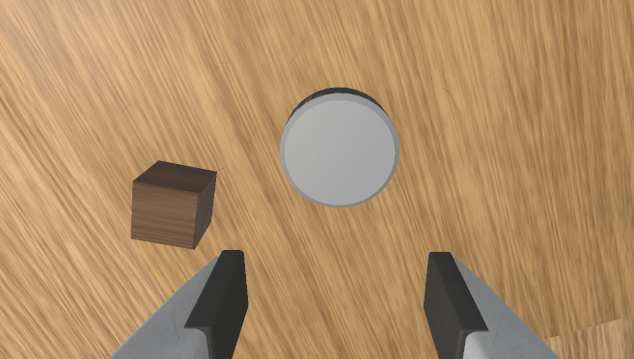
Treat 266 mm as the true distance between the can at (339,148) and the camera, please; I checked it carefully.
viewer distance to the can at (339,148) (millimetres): 266
